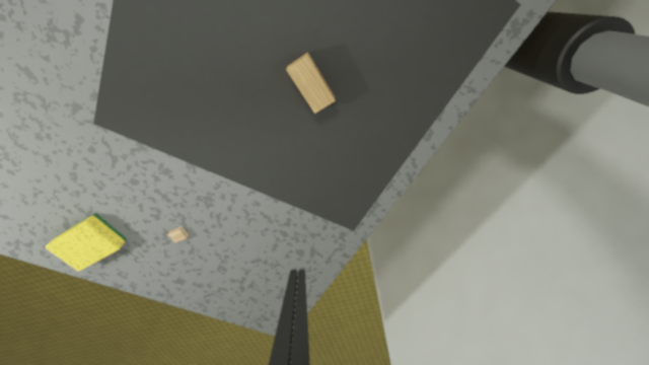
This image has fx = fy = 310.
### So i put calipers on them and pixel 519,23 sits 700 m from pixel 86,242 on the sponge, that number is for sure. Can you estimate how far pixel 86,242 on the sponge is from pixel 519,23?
About 703 mm, going by the photo. Is 700 m a typo?

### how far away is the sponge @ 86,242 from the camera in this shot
It's 512 mm away.

